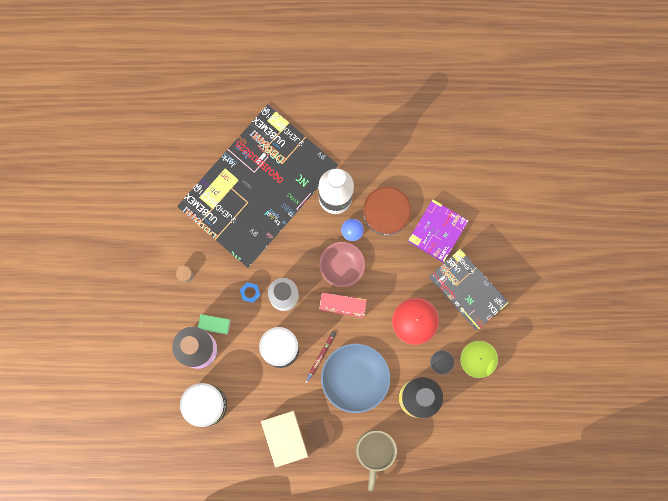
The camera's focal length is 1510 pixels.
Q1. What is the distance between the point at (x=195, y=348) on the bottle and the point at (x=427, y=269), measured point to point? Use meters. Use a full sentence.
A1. The 3D distance between the point at (x=195, y=348) on the bottle and the point at (x=427, y=269) comes to 0.46 metres.

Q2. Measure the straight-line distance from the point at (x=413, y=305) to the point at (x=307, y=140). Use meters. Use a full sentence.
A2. The straight-line distance between the point at (x=413, y=305) and the point at (x=307, y=140) is 0.36 metres.

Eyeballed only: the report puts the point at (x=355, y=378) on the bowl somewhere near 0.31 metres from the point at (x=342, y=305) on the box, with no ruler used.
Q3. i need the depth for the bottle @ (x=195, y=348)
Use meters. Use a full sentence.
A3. The distance from the camera to the bottle @ (x=195, y=348) is 2.48 metres.

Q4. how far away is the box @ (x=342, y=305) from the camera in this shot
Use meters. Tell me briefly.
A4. The box @ (x=342, y=305) is at a depth of 2.6 metres.

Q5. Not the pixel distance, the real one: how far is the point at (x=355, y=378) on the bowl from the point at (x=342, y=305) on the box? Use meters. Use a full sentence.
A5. Measured in 3D, the distance from the point at (x=355, y=378) on the bowl to the point at (x=342, y=305) on the box is 0.15 metres.

